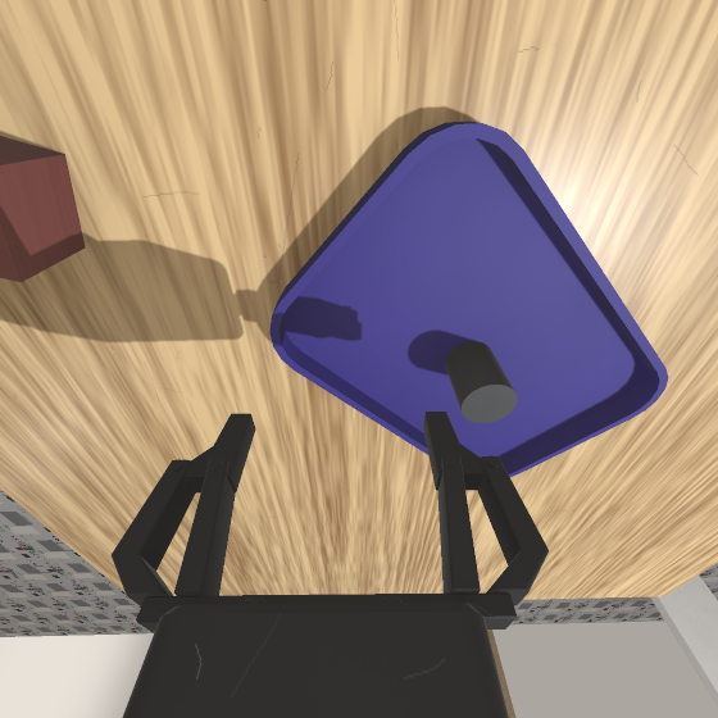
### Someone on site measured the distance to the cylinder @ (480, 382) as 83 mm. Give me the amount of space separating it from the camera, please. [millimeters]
83 mm, as you mentioned.

